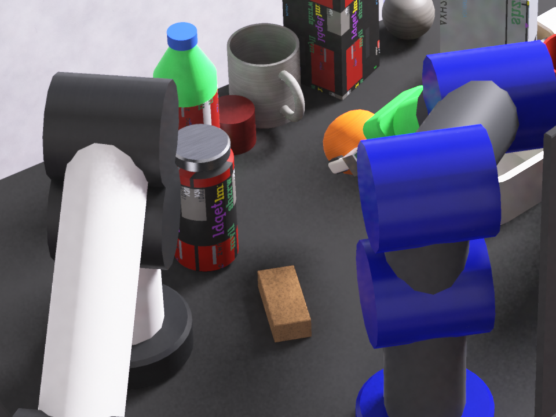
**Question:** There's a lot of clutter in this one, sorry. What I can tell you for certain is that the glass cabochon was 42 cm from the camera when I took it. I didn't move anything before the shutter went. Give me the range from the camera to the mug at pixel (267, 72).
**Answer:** ~296 cm.

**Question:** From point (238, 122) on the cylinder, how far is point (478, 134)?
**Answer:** ~55 cm.

